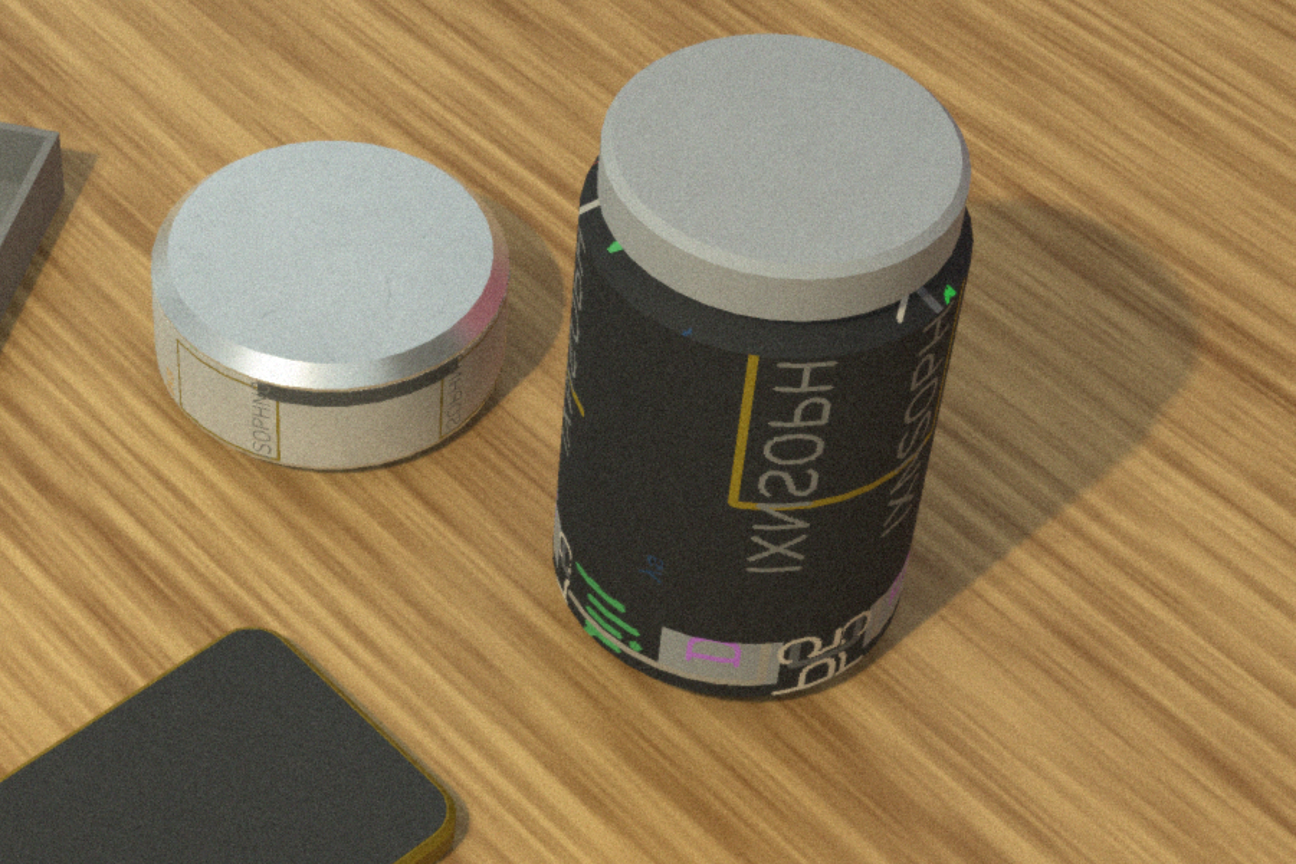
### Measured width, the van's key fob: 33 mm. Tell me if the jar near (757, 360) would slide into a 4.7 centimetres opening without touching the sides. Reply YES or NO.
NO

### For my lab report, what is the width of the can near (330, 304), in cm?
8.2 centimetres

